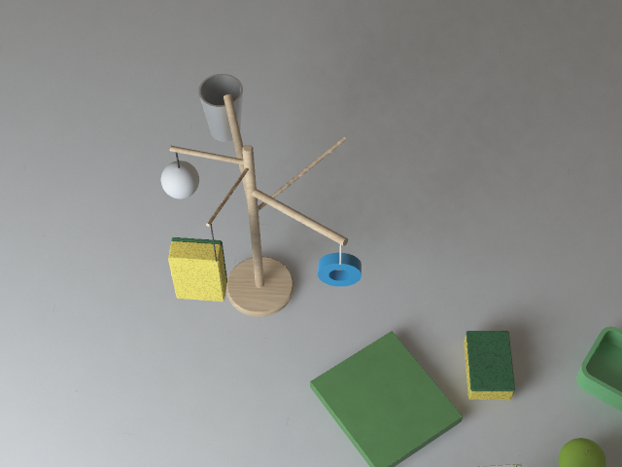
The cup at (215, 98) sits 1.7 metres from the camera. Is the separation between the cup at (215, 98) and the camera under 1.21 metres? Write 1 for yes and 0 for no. 0
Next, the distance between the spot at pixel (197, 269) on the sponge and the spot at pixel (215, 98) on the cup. Going straight from the spot at pixel (197, 269) on the sponge to the spot at pixel (215, 98) on the cup covers 0.32 metres.
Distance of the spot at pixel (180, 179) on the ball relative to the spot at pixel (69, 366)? The straight-line distance between the spot at pixel (180, 179) on the ball and the spot at pixel (69, 366) is 0.4 metres.
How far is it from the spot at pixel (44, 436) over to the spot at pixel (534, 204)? Taking depth into account, the spot at pixel (44, 436) and the spot at pixel (534, 204) are 0.92 metres apart.
